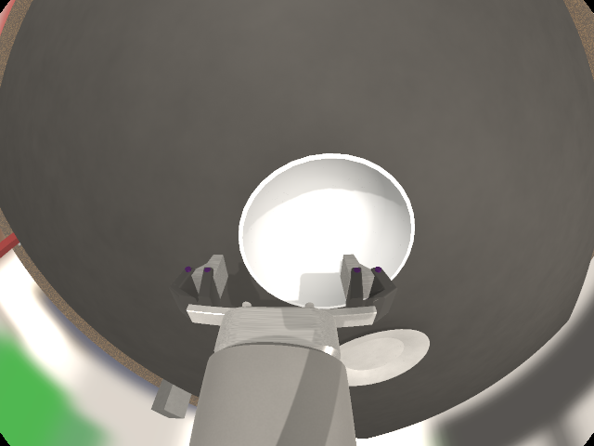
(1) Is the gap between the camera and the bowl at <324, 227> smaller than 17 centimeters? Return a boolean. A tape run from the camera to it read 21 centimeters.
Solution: false
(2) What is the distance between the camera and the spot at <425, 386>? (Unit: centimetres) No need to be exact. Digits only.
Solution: 42
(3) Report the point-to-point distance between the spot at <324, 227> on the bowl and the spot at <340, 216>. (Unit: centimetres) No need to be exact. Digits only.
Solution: 2
